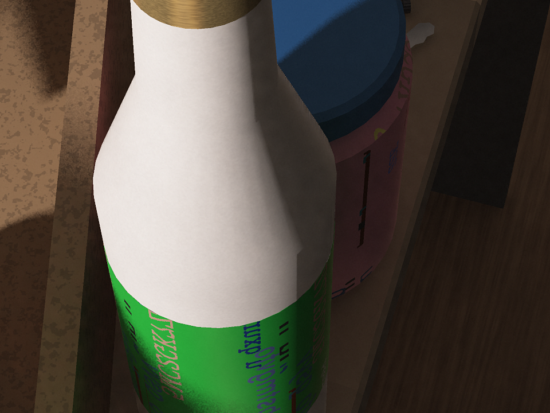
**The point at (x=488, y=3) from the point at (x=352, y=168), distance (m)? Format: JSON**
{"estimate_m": 0.862}

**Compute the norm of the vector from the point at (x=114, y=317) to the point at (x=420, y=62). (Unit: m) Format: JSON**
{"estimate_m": 0.152}

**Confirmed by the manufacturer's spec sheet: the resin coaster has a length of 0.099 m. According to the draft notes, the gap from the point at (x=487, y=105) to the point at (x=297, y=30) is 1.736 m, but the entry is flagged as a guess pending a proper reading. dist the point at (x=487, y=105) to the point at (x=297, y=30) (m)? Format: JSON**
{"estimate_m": 0.975}

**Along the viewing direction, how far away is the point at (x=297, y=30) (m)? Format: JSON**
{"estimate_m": 0.432}

